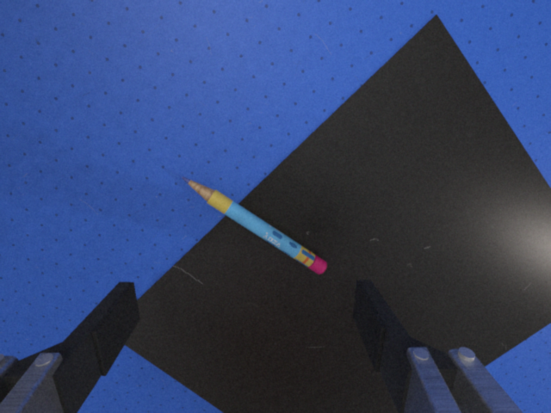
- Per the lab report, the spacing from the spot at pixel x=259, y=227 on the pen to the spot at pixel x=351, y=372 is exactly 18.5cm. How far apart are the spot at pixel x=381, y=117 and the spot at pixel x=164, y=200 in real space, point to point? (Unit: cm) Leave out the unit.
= 17.9
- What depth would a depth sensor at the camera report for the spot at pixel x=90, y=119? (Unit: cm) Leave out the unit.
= 21.1
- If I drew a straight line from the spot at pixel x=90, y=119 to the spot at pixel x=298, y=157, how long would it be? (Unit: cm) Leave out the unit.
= 15.3
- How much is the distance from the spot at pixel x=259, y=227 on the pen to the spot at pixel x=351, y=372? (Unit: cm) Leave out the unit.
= 18.5
